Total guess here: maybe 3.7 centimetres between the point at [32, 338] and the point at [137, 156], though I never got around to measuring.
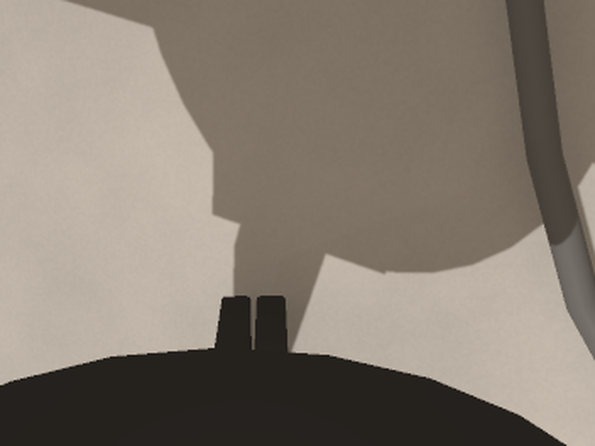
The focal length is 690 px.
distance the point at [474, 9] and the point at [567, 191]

3.4 centimetres

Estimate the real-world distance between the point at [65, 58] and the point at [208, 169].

3.7 centimetres

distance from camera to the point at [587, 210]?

12 centimetres

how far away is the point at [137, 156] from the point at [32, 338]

4.9 centimetres

